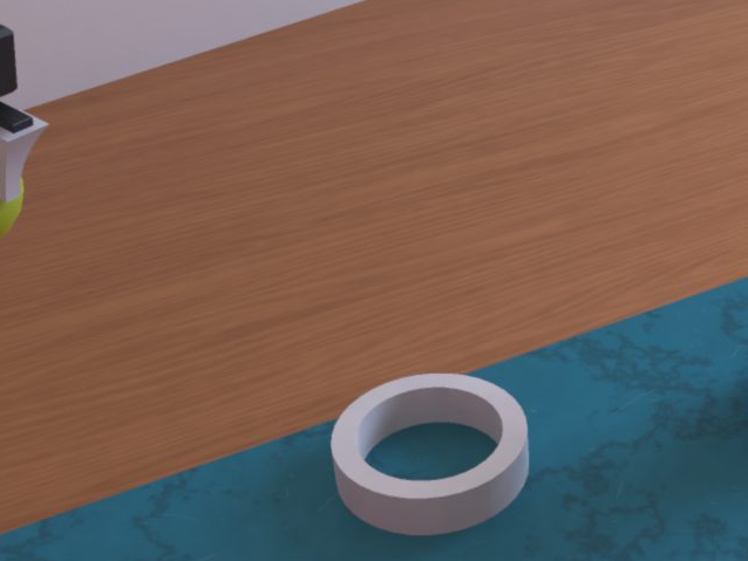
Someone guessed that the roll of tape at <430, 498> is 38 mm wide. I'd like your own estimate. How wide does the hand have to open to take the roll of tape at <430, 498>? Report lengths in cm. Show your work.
Depth: about 66.3 cm
Edge pixels: (332, 454), (528, 454)
Size in the image = 528 - 332 = 196 px
Focal length: about 1310 px
Real size = depth * size in the image / focal length = 66.3 * 196 / 1310 = 9.9 cm
